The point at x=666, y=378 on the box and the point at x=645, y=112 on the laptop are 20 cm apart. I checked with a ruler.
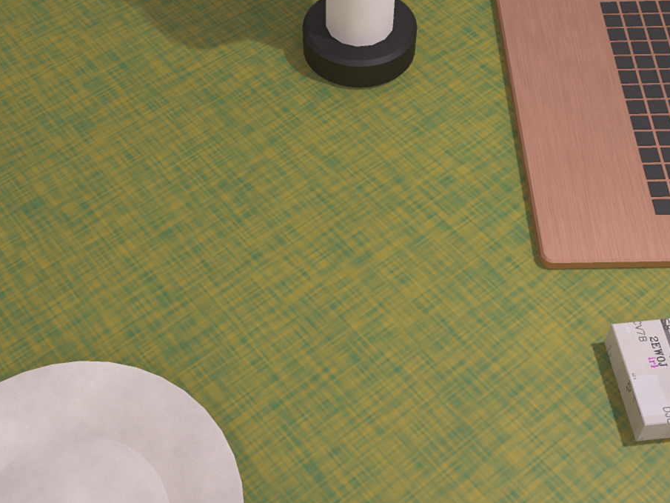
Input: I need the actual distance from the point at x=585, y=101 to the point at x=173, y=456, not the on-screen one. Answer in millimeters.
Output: 349 millimeters
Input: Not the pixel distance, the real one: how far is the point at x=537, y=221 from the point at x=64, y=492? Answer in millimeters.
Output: 309 millimeters
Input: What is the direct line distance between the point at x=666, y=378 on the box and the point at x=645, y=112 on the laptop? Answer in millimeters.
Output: 200 millimeters
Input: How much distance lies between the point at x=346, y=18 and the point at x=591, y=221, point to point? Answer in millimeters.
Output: 202 millimeters
